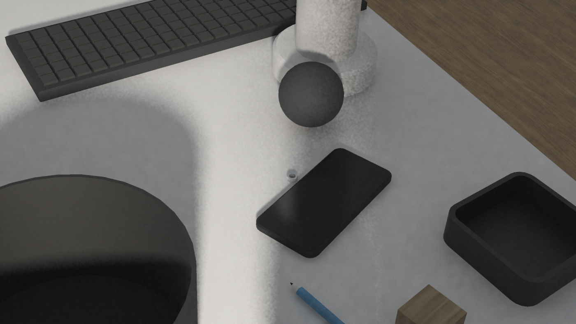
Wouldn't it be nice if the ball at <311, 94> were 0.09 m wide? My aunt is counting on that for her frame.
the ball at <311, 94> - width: 0.068 m
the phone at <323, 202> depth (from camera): 0.739 m
